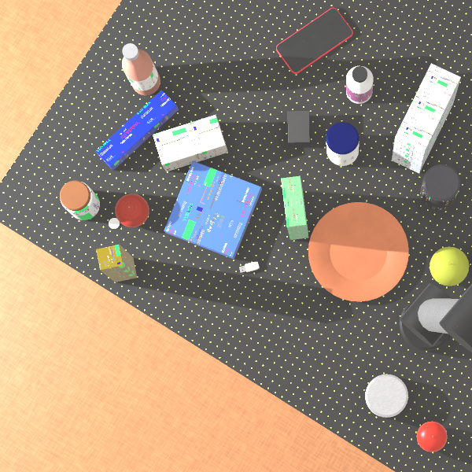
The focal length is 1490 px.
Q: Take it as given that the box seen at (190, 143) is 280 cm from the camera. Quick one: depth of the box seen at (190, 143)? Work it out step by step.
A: Distance from the camera = 280.0 cm (given)
So the depth is 280.0 cm.
